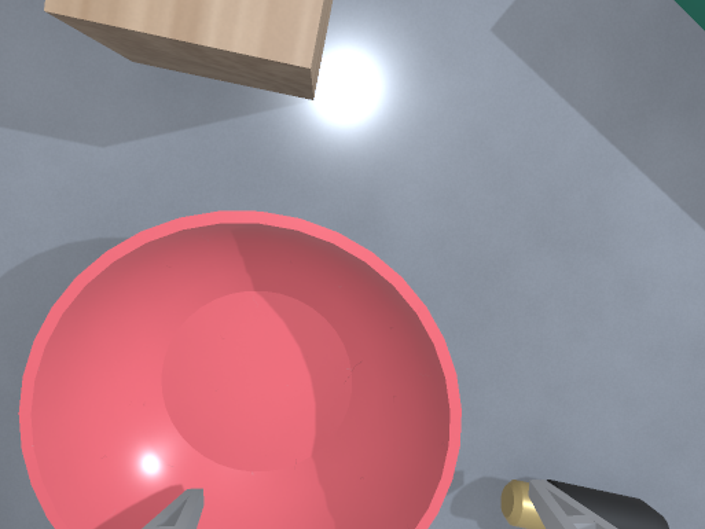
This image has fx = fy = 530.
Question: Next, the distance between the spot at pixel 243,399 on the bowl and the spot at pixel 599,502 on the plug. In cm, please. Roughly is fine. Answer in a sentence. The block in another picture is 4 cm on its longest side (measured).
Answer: Between the spot at pixel 243,399 on the bowl and the spot at pixel 599,502 on the plug, the distance is 12 cm.

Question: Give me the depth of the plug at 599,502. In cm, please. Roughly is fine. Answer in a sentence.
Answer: Relative to the camera, the plug at 599,502 sits at a depth of 17 cm.

